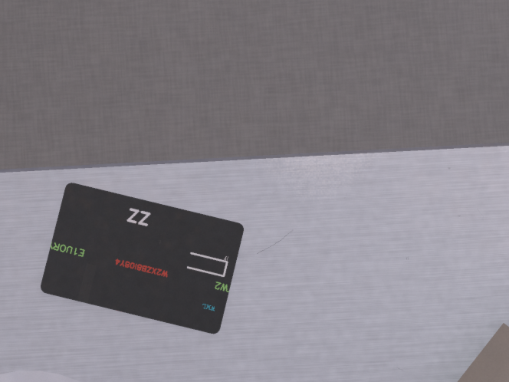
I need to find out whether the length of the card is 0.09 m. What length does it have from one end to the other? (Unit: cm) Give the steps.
Distance from the camera ≈ 155.4 cm
Endpoints: (53, 236), (231, 279)
Span in pixels = sqrt((231 - 53)^2 + (279 - 236)^2) = 183 px
Focal length ≈ 3330 px
Actual span = distance from the camera * span in pixels / focal length = 155.4 * 183 / 3330 = 8.5 cm
